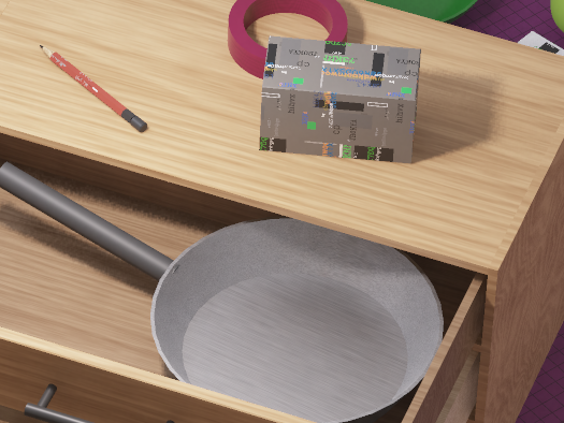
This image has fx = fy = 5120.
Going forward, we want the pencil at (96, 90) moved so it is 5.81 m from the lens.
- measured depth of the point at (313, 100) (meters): 4.22
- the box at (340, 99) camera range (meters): 4.21
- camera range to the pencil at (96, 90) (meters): 4.29
